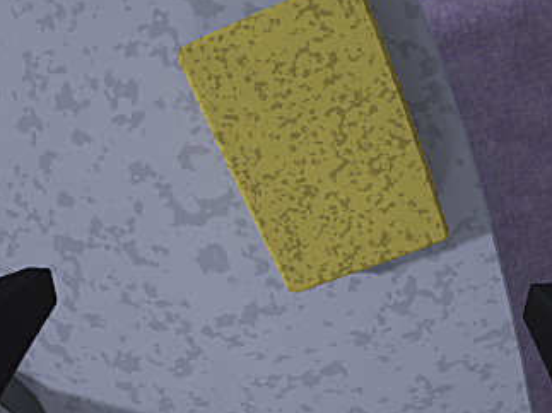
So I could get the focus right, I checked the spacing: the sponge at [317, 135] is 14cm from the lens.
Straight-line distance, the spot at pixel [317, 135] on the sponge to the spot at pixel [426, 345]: 10.6cm.
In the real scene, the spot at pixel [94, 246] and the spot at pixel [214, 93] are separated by 8.6cm, point to point.
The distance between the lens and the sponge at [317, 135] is 14cm.
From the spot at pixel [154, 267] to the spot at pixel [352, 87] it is 10.3cm.
